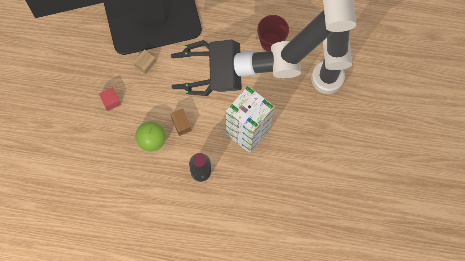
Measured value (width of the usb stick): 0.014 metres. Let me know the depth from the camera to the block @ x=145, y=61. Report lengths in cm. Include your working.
Actual span ≈ 4.2 cm
Edges: (138, 56), (151, 67)
Apparent span = √((151 − 138)² + (67 − 56)²) = 17 px
Focal length ≈ 860 px
Depth = focal length × actual span ÷ apparent span = 860 × 4.2 ÷ 17 = 212.5 cm
